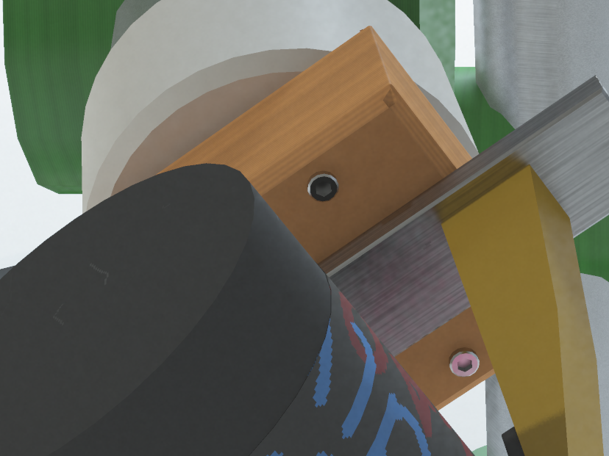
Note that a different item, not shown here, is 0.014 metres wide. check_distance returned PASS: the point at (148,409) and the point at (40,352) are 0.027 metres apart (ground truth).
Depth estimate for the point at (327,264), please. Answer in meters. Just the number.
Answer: 0.368
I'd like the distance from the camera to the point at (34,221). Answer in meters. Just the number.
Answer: 1.339
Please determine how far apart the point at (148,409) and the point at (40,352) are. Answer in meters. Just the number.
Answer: 0.027
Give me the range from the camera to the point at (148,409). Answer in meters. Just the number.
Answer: 0.242
